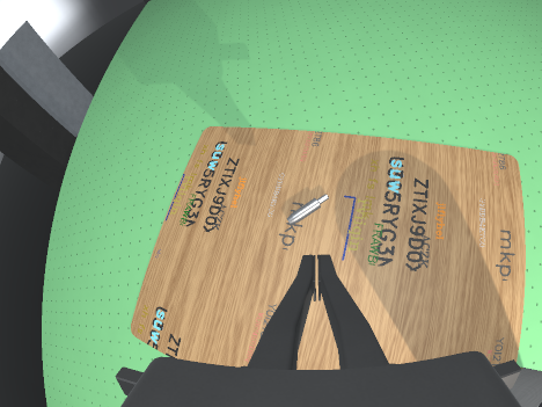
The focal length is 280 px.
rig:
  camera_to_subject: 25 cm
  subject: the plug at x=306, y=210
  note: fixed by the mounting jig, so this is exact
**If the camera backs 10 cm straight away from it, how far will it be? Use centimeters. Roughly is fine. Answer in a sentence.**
That comes to 35 cm.

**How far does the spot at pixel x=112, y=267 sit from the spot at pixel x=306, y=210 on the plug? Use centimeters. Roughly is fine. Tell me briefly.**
Straight line: 25 cm.

